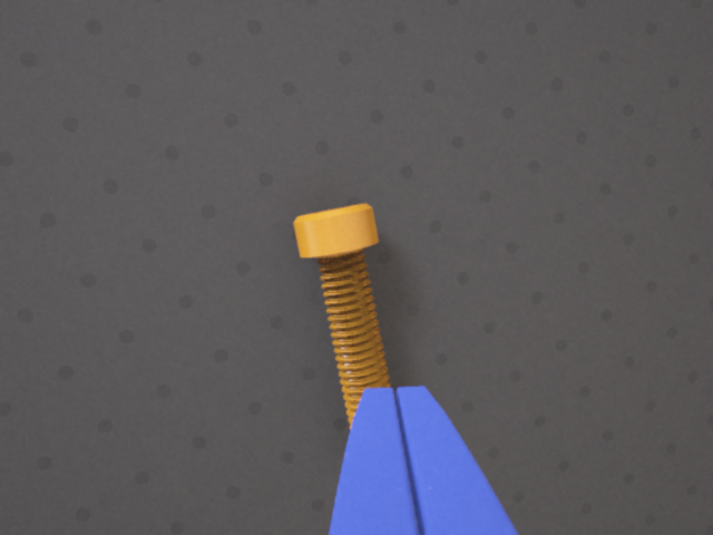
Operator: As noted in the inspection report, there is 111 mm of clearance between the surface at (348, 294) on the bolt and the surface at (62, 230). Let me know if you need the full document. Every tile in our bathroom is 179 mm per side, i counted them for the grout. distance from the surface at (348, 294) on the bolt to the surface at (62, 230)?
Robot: 111 mm.
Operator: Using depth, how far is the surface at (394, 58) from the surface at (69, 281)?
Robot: 156 mm.
